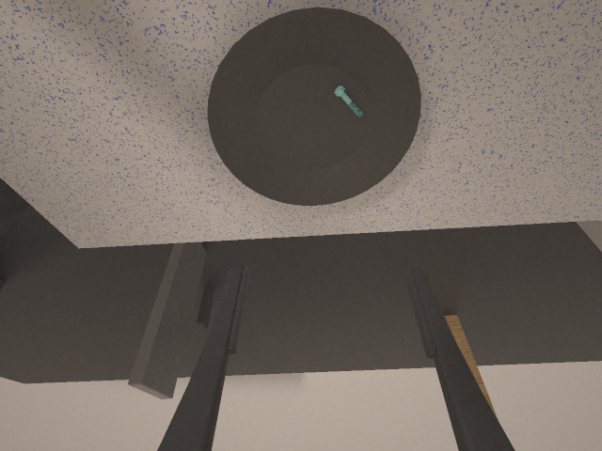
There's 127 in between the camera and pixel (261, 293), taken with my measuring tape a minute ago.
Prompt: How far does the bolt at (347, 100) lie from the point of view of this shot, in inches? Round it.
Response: 14

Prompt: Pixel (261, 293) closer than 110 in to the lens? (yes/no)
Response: No

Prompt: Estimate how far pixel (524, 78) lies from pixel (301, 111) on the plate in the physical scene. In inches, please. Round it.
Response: 11

